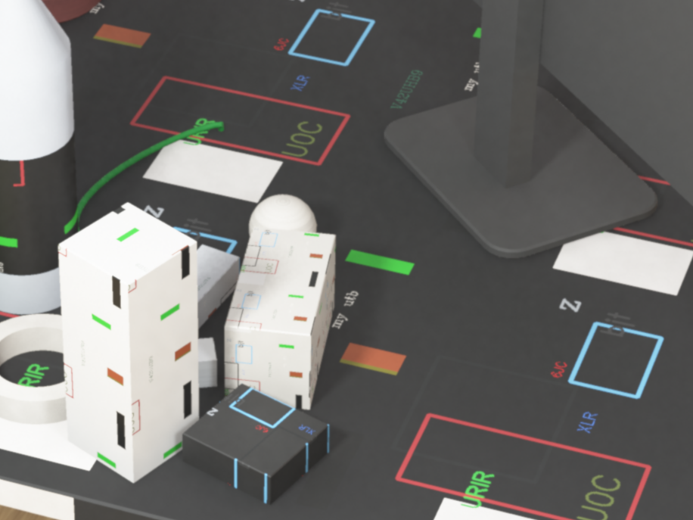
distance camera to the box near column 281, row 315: 7.3ft
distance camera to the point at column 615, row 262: 7.9ft
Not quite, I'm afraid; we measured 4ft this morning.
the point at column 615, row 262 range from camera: 4ft
